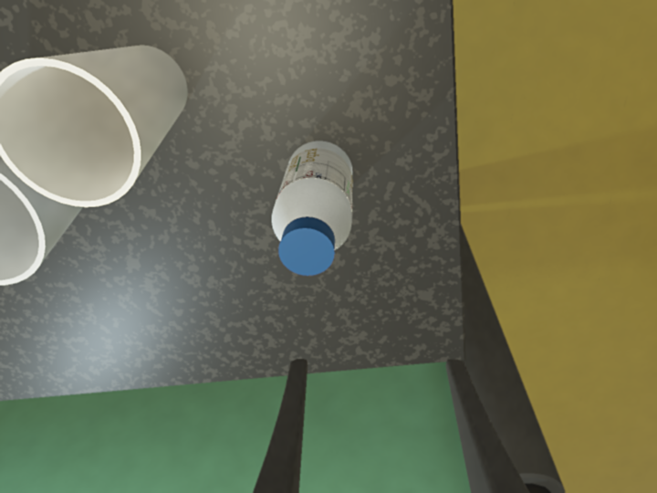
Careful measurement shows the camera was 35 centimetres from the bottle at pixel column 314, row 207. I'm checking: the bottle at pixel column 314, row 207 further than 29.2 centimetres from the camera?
yes
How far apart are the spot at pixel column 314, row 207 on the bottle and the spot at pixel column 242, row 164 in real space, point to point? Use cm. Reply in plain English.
Measured point to point, the spot at pixel column 314, row 207 on the bottle and the spot at pixel column 242, row 164 are 14.8 centimetres apart.
